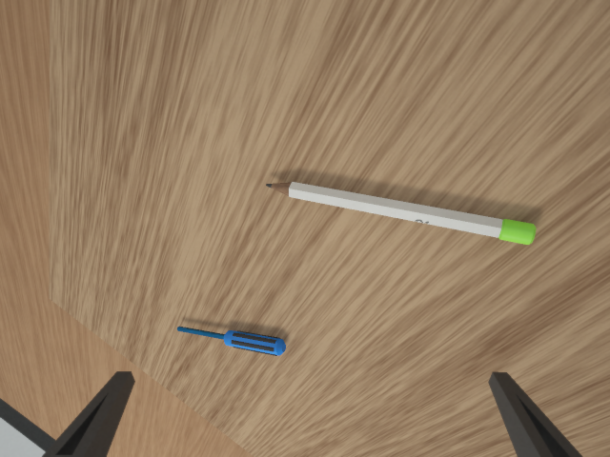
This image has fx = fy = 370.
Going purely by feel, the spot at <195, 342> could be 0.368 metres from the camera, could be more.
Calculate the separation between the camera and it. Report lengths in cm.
32.7 cm.
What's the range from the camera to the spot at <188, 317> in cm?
31.3 cm.
